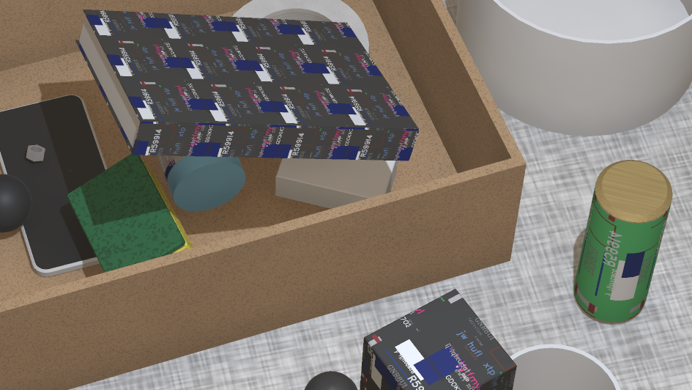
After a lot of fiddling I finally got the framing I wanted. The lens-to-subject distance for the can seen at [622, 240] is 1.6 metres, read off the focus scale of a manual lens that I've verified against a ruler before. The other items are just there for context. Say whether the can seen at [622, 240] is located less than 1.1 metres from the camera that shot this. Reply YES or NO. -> NO
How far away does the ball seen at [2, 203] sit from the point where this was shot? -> 1.7 metres
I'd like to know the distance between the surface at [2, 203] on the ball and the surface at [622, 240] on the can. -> 0.5 metres
